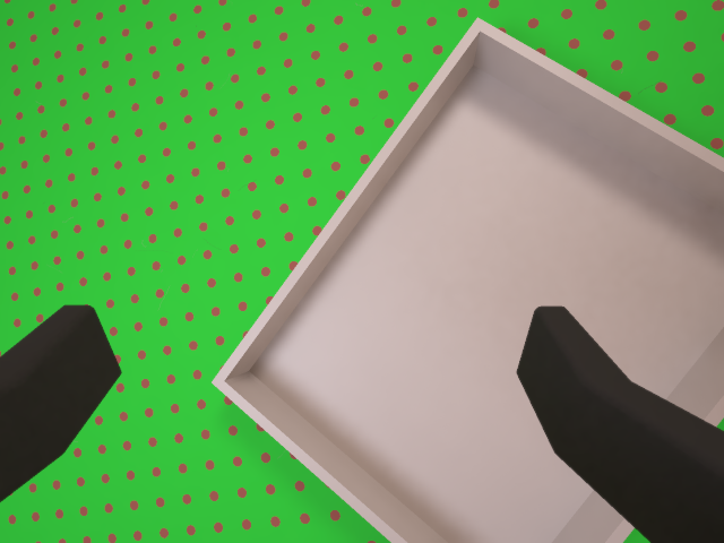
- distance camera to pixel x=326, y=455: 268 millimeters.
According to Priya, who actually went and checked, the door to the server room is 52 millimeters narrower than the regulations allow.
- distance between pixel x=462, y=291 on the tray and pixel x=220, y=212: 203 millimeters.
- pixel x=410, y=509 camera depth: 276 millimeters.
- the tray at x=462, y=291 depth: 280 millimeters.
